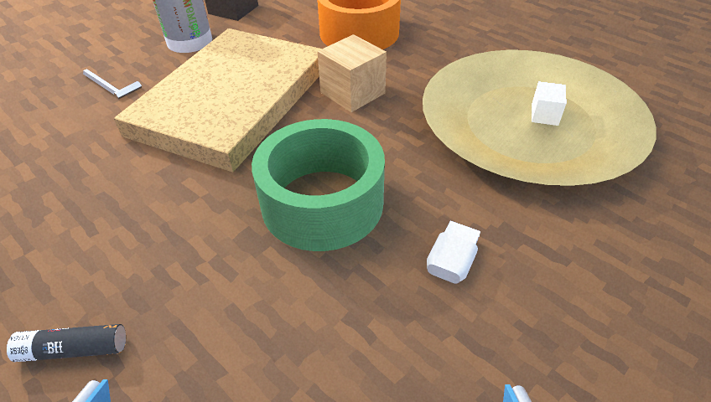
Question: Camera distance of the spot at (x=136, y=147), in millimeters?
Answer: The distance between the lens and the spot at (x=136, y=147) is 460 millimeters.

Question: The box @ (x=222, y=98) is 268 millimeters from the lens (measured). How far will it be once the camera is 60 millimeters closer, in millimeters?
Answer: That would be 208 millimeters.

